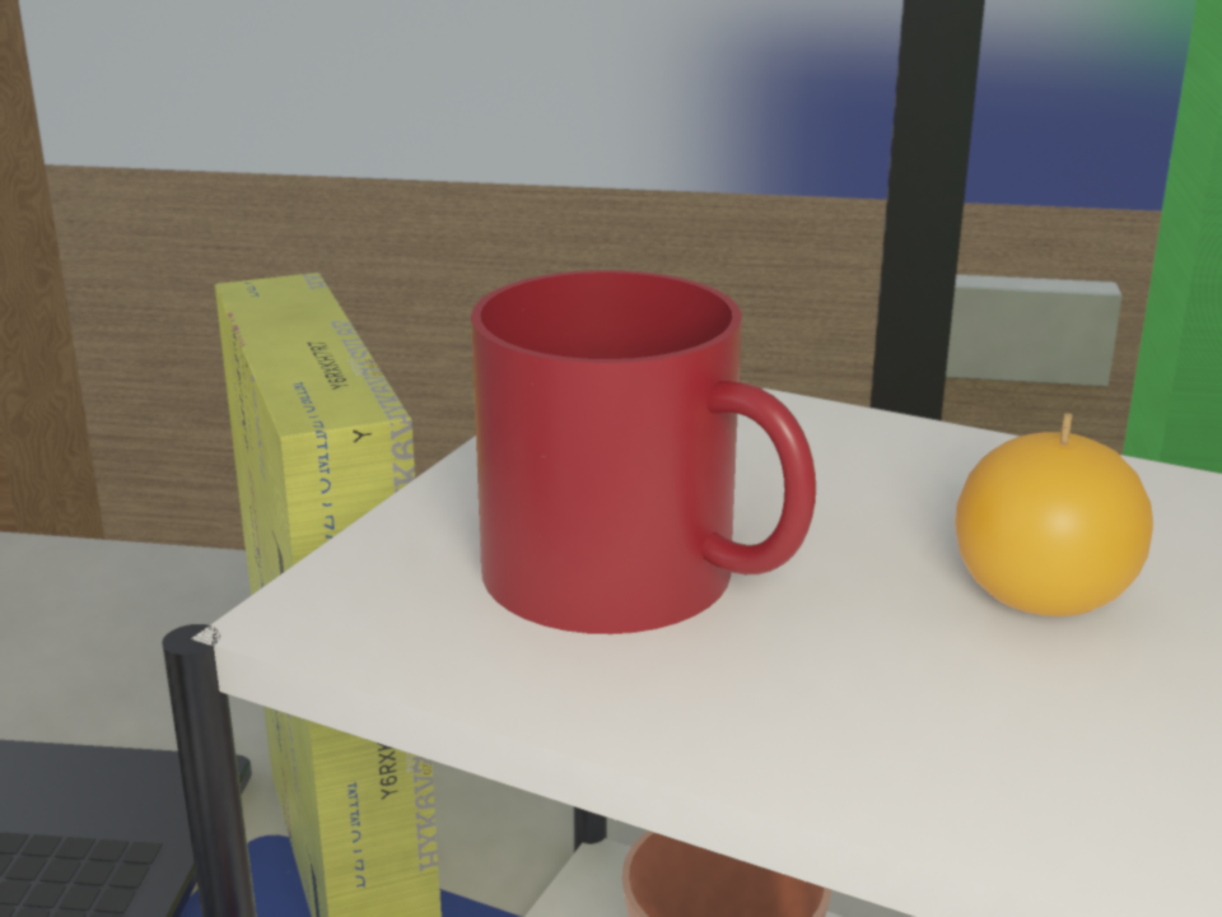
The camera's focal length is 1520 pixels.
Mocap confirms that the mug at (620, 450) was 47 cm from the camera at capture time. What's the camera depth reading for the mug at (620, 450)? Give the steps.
Distance = 47.0 cm, as given
So the depth is 47.0 cm.
